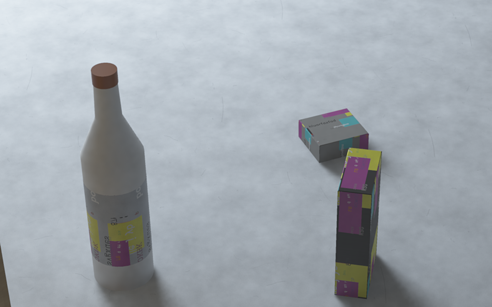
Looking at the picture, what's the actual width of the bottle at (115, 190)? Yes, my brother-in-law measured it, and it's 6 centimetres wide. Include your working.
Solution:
True size = 6.0 cm, as given
So the width is 6.0 cm.
